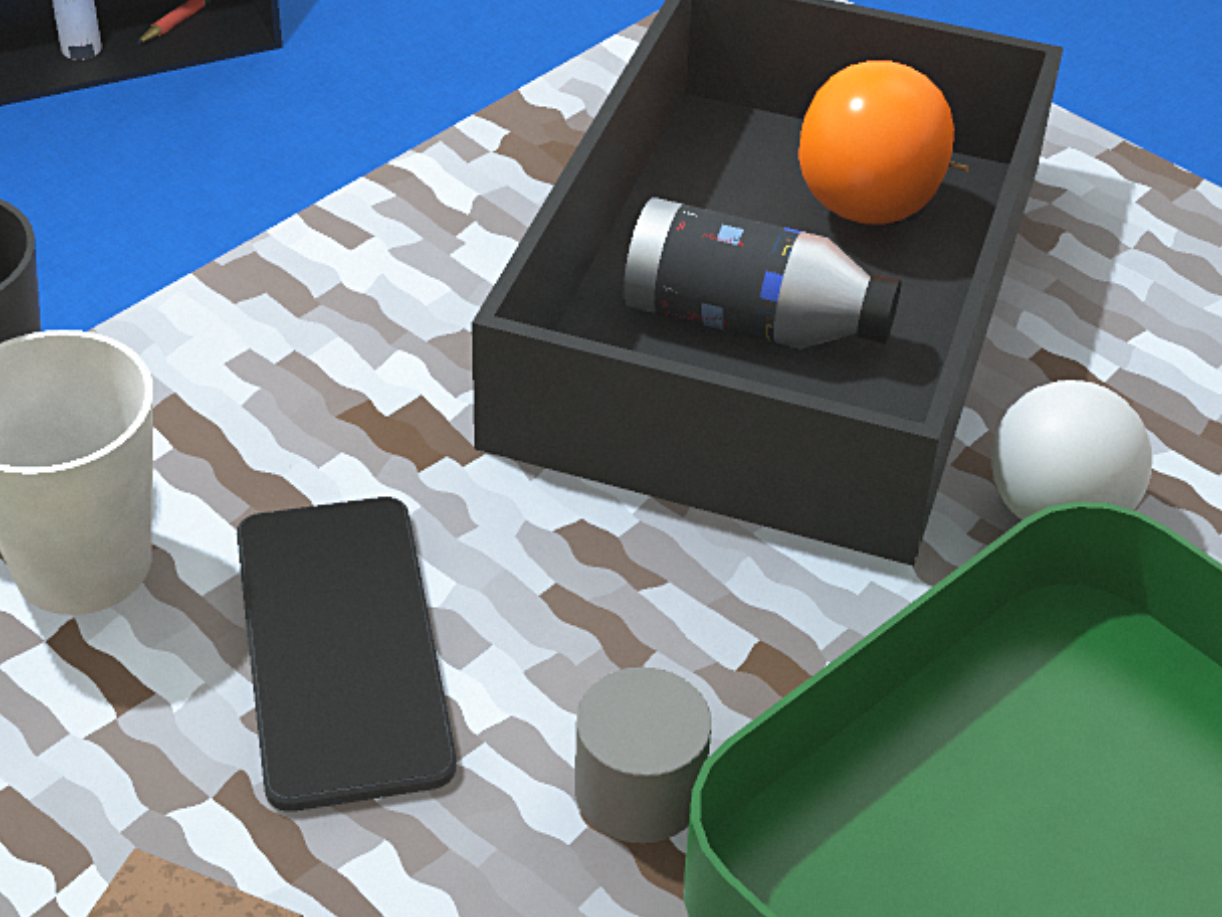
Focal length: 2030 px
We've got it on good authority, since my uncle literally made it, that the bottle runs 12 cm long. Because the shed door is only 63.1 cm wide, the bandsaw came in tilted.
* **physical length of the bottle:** 12 cm
